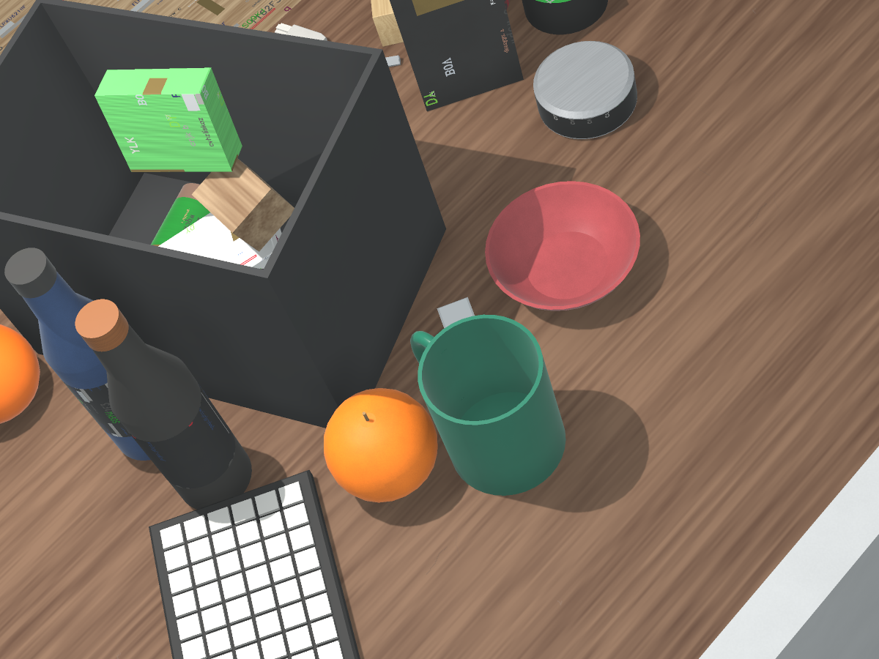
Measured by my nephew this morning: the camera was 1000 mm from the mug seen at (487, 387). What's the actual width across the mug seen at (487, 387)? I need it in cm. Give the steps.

Depth = 100.0 cm (from the question)
Edge pixels: (434, 422), (552, 387)
Apparent size = sqrt((552 - 434)^2 + (422 - 387)^2) = 123 px
Focal length ≈ 1510 px
Real size = depth * apparent size / focal length = 100.0 * 123 / 1510 = 8.1 cm
